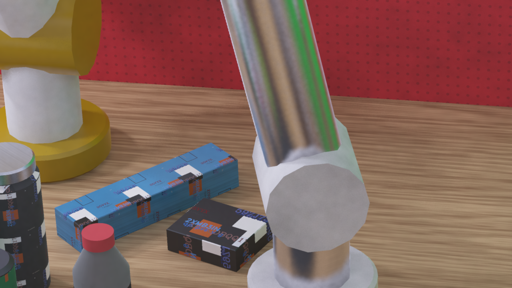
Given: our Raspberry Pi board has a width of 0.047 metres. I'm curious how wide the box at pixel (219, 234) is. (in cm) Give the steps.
Distance ≈ 214.0 cm
Edges: (176, 221), (262, 247)
Apparent size = √((262 − 176)² + (247 − 221)²) = 90 px
Focal length ≈ 2090 px
True size = distance × apparent size ÷ focal length = 214.0 × 90 ÷ 2090 = 9.2 cm
